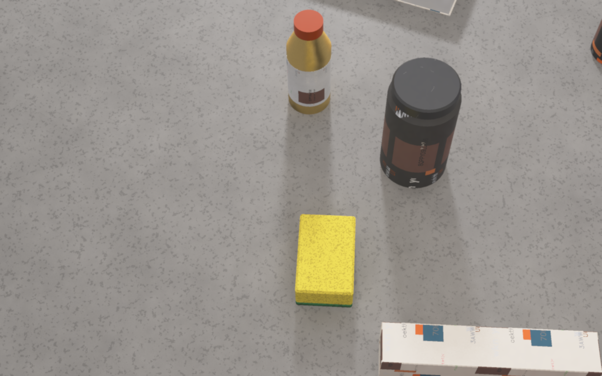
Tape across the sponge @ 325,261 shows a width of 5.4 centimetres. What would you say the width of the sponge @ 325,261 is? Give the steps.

Real size ≈ 5.4 cm, as given
Answer: 5.4 cm
